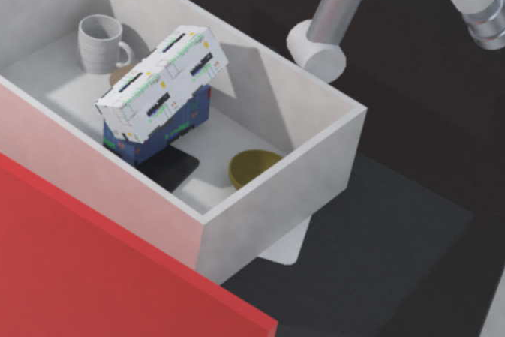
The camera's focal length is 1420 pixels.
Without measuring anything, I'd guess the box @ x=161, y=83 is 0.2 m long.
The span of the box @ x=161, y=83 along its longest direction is 0.22 m.
